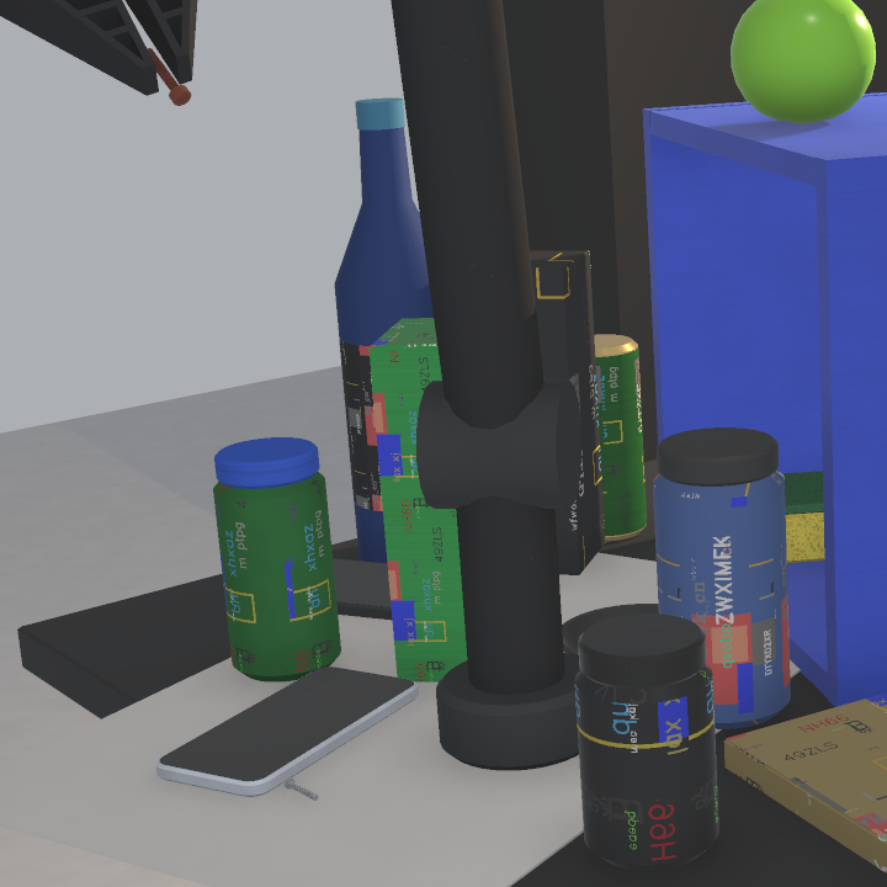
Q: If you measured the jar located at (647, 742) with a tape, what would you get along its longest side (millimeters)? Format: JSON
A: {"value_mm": 112}
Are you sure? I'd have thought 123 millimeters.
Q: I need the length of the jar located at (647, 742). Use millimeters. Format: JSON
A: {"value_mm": 112}
